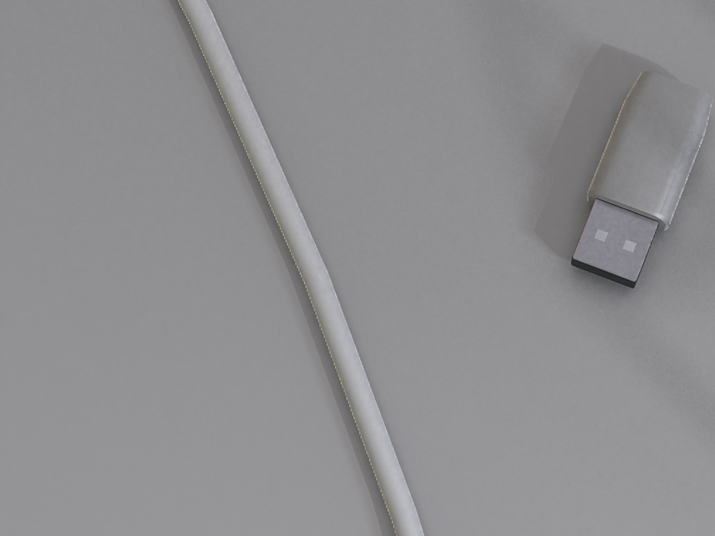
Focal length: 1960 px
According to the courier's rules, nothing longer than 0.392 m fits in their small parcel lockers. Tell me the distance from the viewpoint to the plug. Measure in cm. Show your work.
True span ≈ 1.5 cm
Opposite edges: (599, 163), (681, 194)
Span in pixels = √((681 - 599)² + (194 - 163)²) = 88 px
Depth = focal length × true span / span in pixels = 1960 × 1.5 / 88 = 33.4 cm
